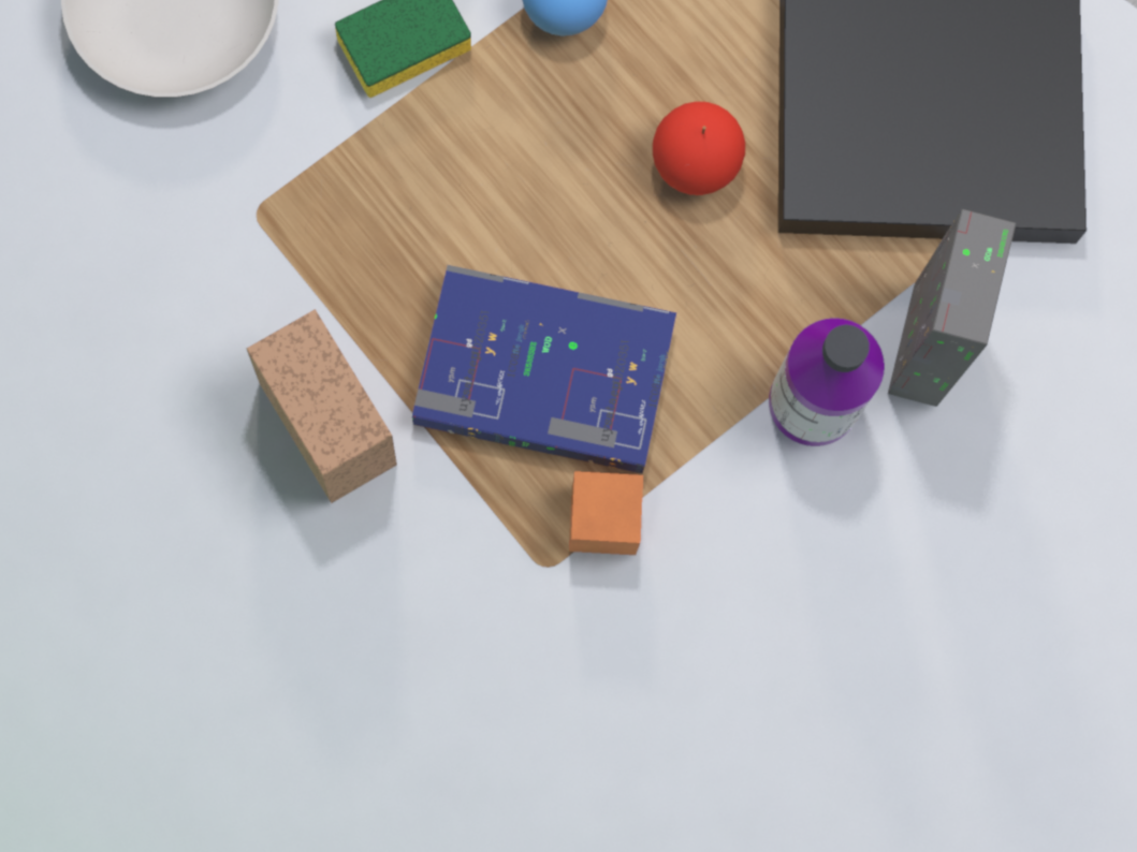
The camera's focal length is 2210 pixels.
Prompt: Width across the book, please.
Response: 0.17 m

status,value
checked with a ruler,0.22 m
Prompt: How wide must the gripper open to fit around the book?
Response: 0.22 m

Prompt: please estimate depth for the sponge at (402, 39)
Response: 2.13 m

